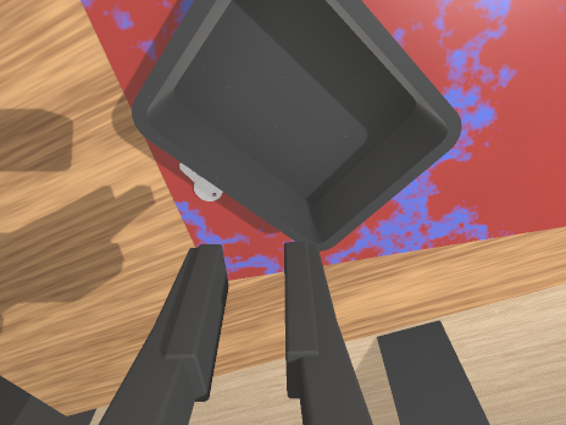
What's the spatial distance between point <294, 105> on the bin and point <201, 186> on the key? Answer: 10 centimetres
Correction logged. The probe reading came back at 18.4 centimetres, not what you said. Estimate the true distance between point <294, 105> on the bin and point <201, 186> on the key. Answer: 18.4 centimetres
